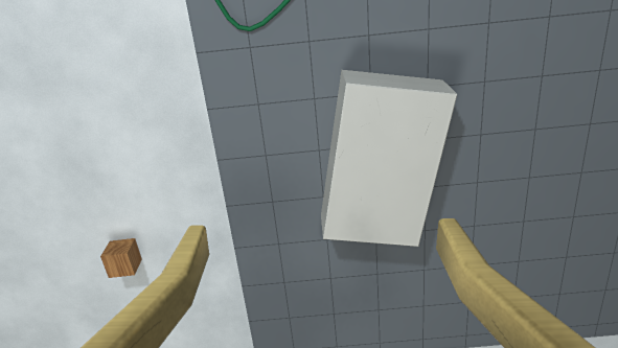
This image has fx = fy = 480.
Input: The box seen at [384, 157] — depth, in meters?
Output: 0.342 metres.
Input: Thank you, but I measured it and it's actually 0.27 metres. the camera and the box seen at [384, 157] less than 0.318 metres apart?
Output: Yes.
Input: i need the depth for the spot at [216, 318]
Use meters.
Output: 0.358 metres.
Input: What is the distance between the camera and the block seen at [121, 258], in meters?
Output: 0.311 metres.
